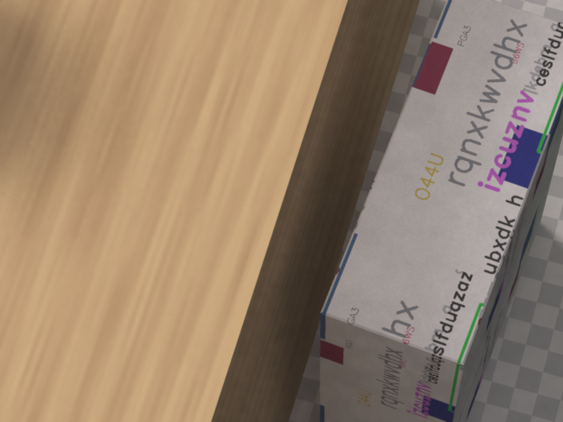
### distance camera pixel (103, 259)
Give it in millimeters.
823 millimeters.

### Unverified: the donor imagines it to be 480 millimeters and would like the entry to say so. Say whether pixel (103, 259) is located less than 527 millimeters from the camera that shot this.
No.

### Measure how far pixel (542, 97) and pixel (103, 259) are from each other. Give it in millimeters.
206 millimeters.

